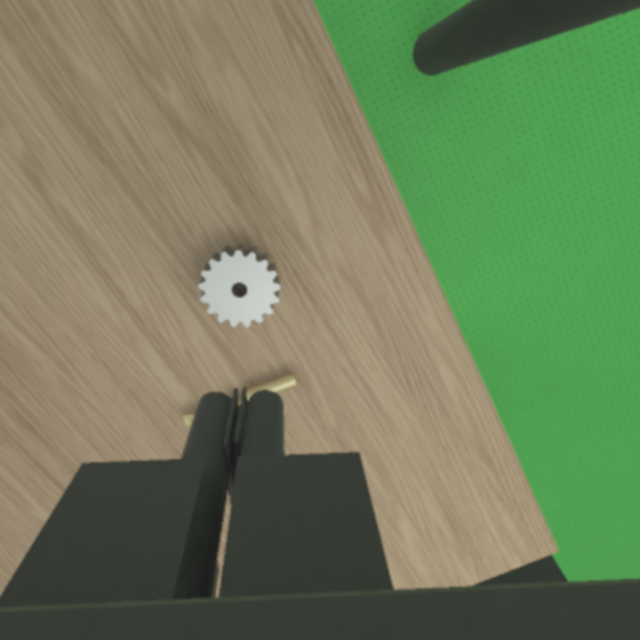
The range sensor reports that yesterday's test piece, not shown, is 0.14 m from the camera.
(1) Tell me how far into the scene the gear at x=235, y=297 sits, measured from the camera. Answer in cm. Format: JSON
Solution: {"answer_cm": 26.4}
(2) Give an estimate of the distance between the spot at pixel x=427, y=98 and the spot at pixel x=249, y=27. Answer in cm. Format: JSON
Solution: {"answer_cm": 93.7}
